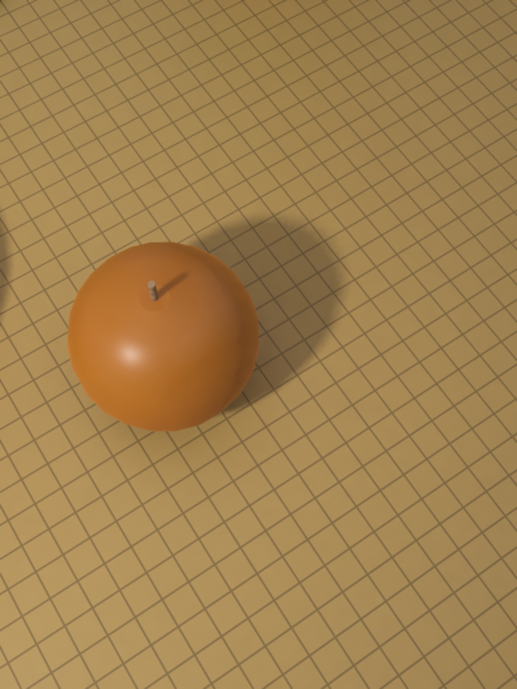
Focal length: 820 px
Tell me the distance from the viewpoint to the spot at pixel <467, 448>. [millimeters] 324mm
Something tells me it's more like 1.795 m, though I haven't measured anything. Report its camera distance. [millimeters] 324mm
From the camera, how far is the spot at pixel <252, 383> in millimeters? 334mm
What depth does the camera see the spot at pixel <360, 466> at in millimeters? 320mm
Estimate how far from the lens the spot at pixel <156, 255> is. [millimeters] 287mm
